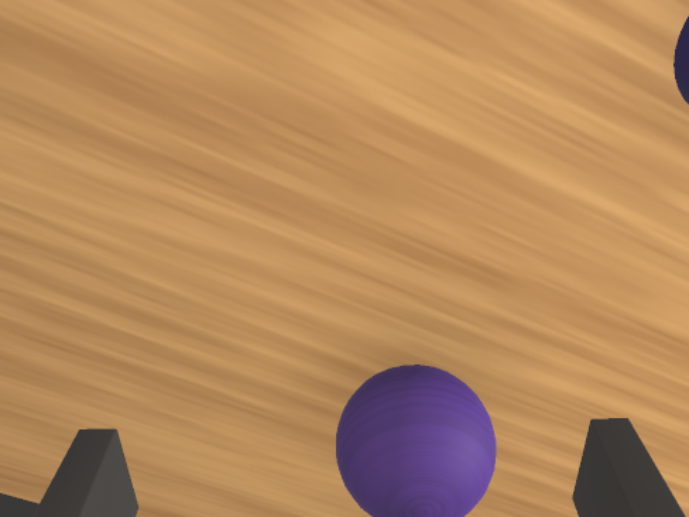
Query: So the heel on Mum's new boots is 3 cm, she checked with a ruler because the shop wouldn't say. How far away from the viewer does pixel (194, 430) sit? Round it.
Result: Approx. 27 cm
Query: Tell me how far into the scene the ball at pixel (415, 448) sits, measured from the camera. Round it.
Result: Approx. 20 cm
